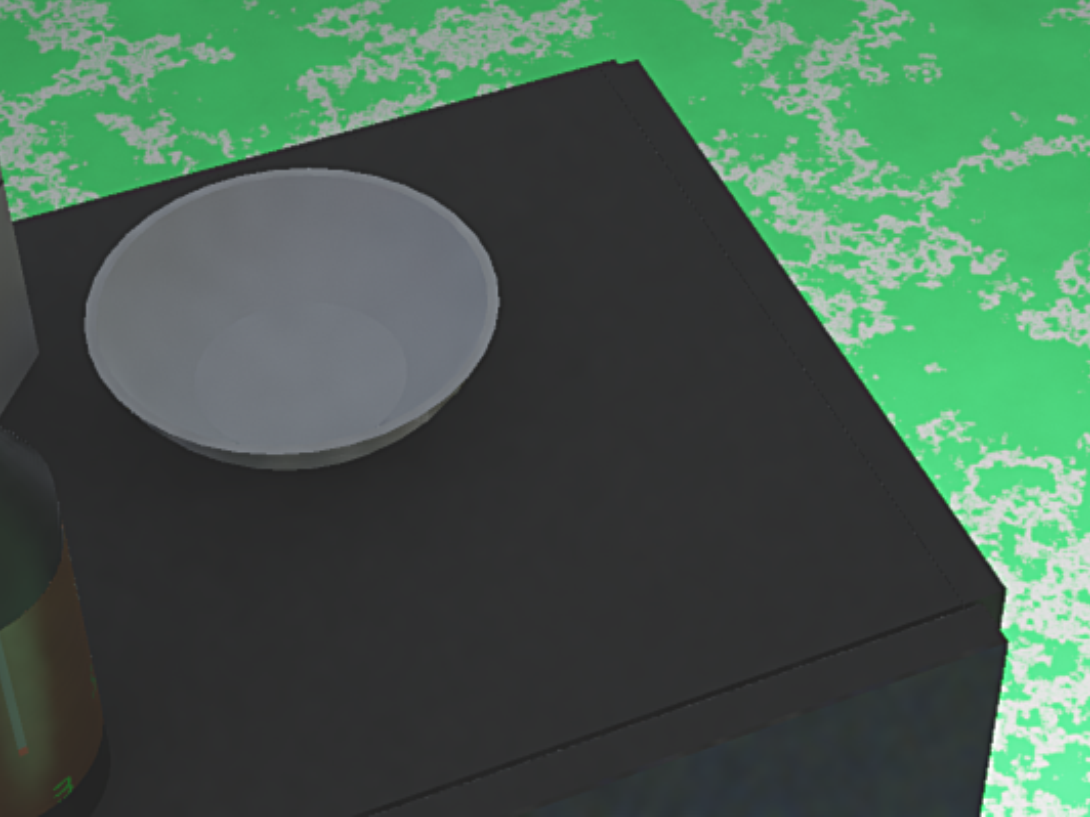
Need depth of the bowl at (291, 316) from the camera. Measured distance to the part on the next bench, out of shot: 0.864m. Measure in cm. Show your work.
Actual span ≈ 10.9 cm
Endpoints: (87, 319), (494, 319)
Span in the image = 494 - 87 = 407 px
Focal length ≈ 2720 px
Depth = focal length * actual span / span in the image = 2720 * 10.9 / 407 = 72.8 cm
